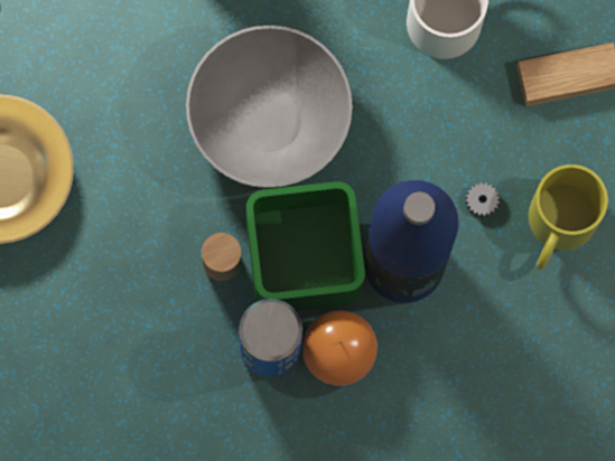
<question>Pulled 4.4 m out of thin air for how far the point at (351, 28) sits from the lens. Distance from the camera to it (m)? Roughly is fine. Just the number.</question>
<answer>3.3</answer>
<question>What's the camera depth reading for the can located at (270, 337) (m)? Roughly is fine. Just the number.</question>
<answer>3.1</answer>
